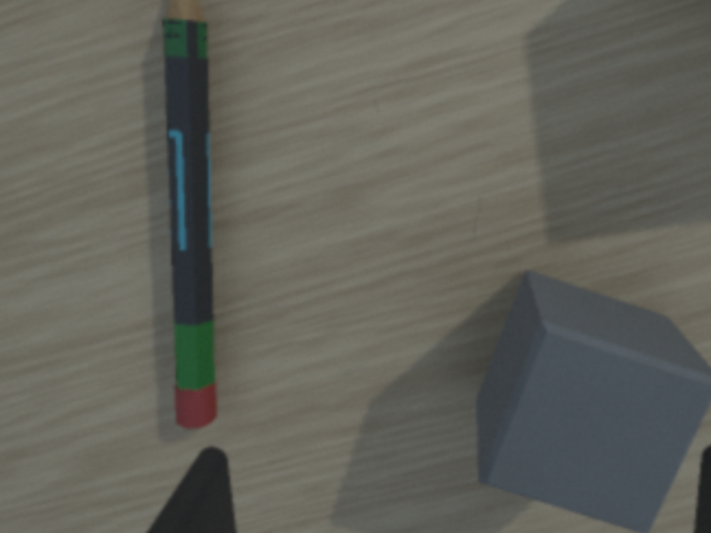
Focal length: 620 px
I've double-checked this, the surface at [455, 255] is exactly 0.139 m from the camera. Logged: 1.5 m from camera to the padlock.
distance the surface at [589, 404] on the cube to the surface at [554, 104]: 0.062 m
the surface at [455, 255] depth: 0.139 m
